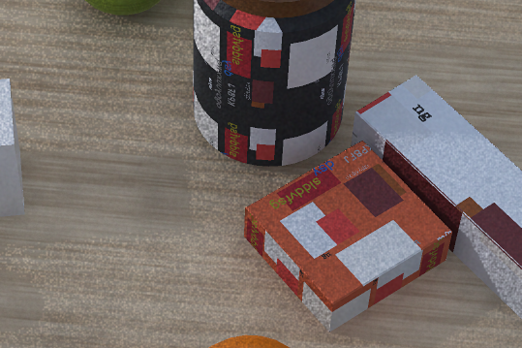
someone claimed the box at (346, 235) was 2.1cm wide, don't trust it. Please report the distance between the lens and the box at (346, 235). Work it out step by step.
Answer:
True span ~ 8.4 cm
Endpoints: (279, 275), (412, 192)
Span in the image = sqrt((412 - 279)**2 + (275 - 192)**2) = 157 px
Focal length ~ 1590 px
Distance = focal length * true span / span in the image = 1590 * 8.4 / 157 = 85.1 cm
